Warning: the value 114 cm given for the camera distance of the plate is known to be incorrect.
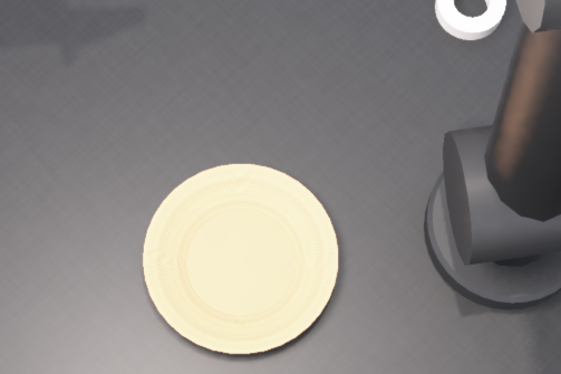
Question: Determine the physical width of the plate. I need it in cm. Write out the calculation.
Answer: Distance ~ 150.2 cm
Endpoints: (144, 259), (337, 259)
Size in pixels = 337 - 144 = 193 px
Focal length ~ 1870 px
True size = distance * size in pixels / focal length = 150.2 * 193 / 1870 = 15.5 cm
